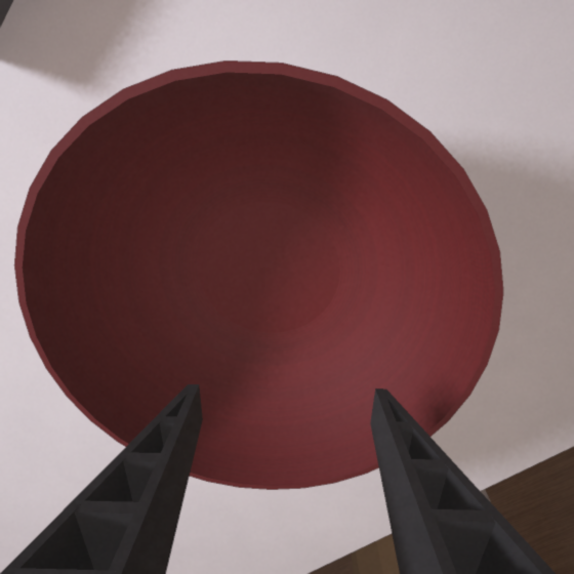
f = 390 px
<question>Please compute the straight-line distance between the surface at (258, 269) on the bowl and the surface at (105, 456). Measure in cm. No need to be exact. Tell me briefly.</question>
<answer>Around 19 cm, point to point.</answer>
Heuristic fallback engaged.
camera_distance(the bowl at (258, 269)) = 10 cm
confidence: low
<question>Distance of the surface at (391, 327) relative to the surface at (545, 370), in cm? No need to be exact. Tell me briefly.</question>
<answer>About 11 cm.</answer>
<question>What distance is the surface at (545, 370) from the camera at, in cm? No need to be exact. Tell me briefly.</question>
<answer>Depth: 23 cm.</answer>
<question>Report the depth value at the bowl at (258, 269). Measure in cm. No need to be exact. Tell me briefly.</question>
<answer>Estimated at 20 cm.</answer>
